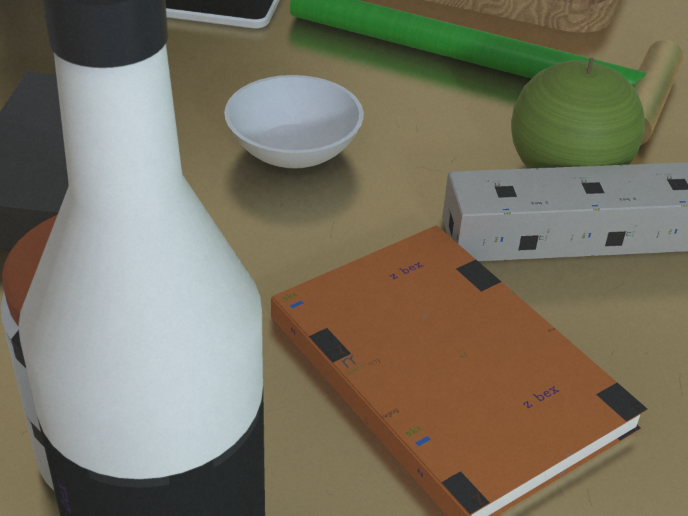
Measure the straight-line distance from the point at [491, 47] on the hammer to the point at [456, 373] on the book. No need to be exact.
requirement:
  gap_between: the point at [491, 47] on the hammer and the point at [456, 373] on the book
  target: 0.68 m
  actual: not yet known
Straight line: 0.33 m.

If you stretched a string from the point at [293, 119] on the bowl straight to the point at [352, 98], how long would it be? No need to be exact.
approx 0.05 m

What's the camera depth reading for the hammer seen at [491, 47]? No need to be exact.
I'd estimate 0.79 m.

